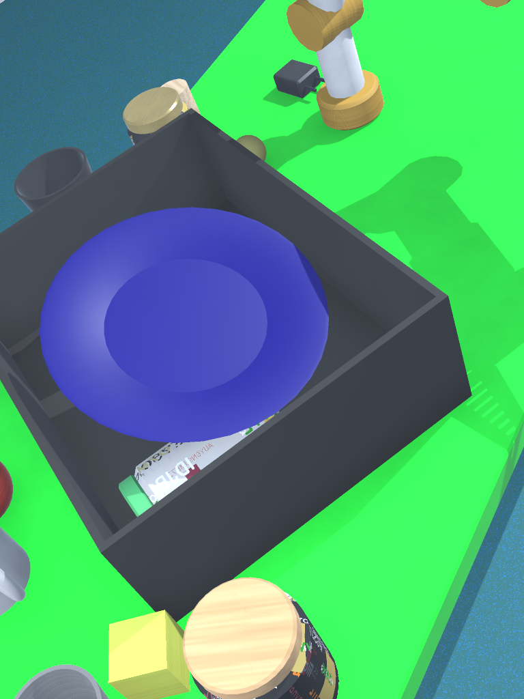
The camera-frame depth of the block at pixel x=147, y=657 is 62.1 centimeters.
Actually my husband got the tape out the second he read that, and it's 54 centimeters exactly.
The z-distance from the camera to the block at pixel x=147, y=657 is 54 centimeters.
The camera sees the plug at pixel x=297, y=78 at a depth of 92.9 centimeters.
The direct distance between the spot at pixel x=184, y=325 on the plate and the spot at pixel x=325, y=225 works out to 12.8 centimeters.
